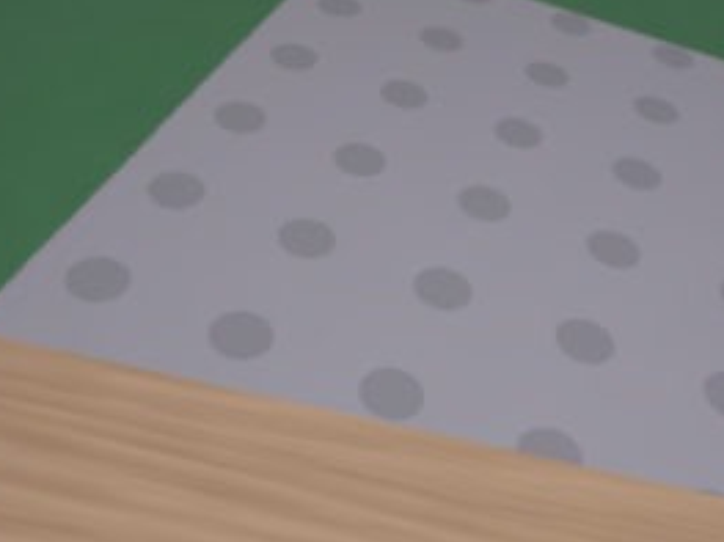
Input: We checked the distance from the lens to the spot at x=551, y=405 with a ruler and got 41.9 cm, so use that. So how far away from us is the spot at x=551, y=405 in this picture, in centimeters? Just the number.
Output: 41.9
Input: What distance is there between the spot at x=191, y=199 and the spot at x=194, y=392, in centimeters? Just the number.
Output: 11.3
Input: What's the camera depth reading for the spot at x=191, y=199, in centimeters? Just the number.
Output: 47.9
